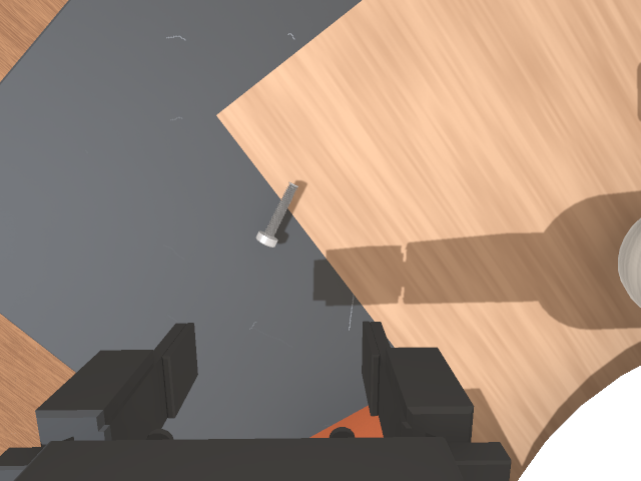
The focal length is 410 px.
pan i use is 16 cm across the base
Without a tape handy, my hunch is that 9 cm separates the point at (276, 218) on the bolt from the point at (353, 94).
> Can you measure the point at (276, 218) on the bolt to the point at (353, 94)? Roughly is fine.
They're about 6 cm apart.
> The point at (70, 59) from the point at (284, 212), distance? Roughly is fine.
~11 cm
